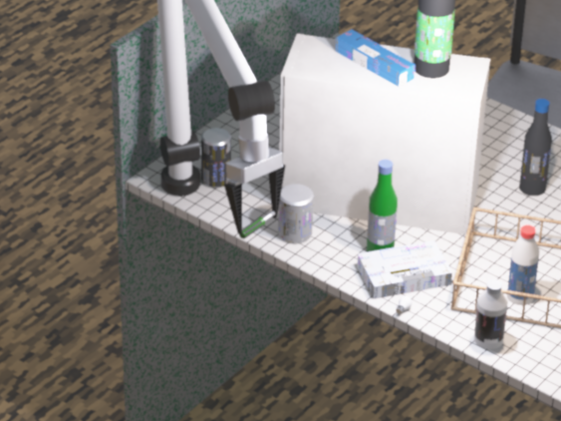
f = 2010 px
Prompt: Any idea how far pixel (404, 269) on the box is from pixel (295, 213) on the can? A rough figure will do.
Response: 26 centimeters

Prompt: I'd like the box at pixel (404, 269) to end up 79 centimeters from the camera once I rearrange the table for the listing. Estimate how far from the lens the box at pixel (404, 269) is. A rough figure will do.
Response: 419 centimeters

